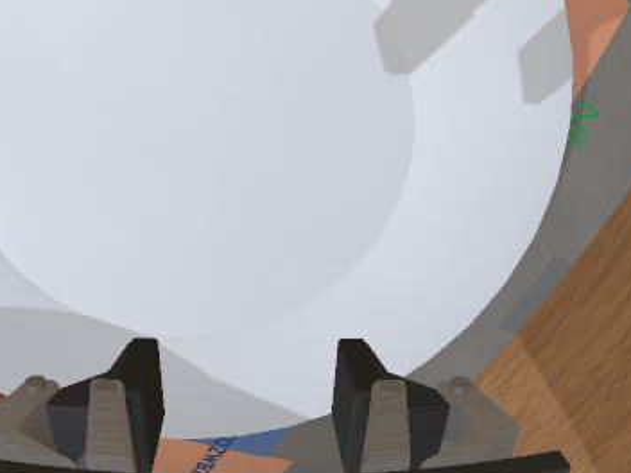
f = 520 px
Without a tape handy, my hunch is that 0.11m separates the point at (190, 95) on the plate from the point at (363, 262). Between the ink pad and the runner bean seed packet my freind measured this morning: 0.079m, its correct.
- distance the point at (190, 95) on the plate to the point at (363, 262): 0.089m
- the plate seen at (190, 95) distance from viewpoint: 0.151m
